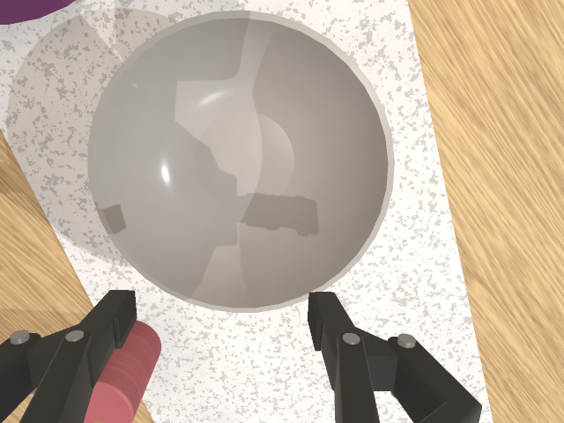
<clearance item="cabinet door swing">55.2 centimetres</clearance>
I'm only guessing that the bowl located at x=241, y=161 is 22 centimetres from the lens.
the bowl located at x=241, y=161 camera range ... 22.8 centimetres
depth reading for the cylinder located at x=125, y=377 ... 21.8 centimetres
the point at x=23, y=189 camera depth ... 23.6 centimetres
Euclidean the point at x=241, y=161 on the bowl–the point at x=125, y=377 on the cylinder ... 14.2 centimetres
